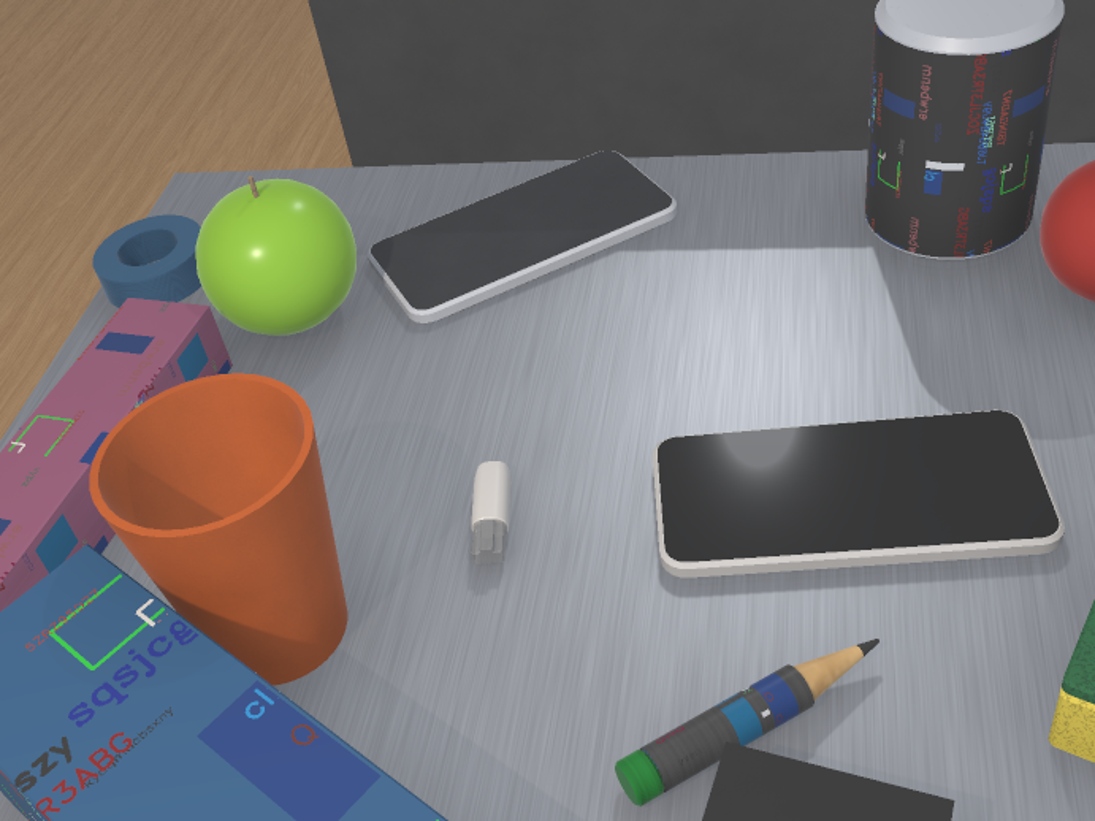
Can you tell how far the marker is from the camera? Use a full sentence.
In camera coordinates, the marker has a depth of 400 mm.
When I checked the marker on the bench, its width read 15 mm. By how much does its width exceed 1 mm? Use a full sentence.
That would be 14 mm.
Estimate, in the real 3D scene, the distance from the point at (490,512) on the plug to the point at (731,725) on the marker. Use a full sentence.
Measured point to point, the point at (490,512) on the plug and the point at (731,725) on the marker are 134 mm apart.
